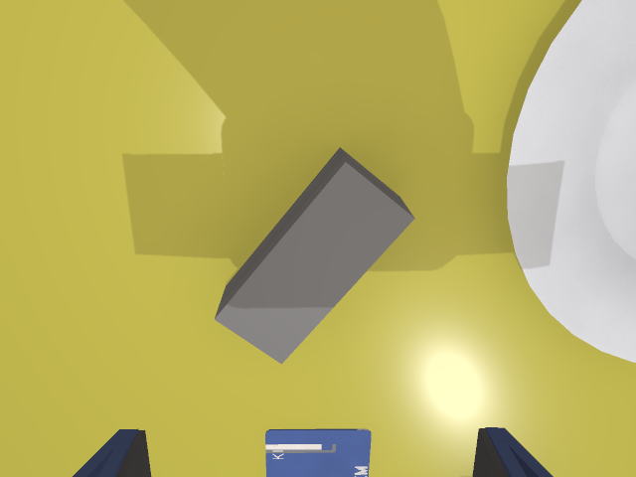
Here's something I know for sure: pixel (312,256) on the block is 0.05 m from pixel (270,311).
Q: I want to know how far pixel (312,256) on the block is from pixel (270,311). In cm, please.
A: 5 cm
